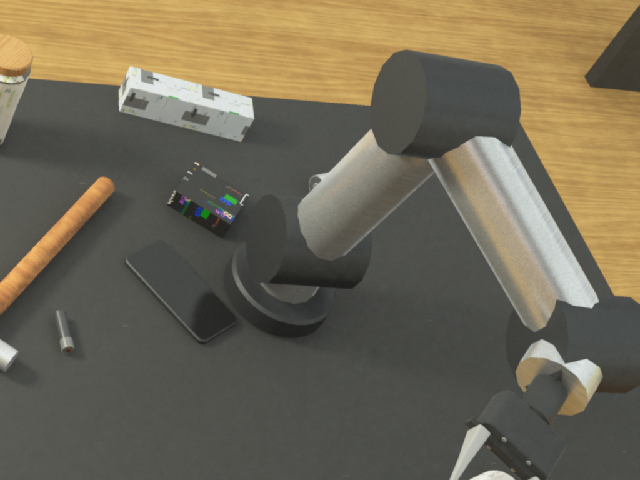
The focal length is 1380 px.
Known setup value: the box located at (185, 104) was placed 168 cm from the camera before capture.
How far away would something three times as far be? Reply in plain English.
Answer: That comes to 504 cm.
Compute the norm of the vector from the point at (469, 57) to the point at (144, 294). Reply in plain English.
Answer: I get 184 cm.
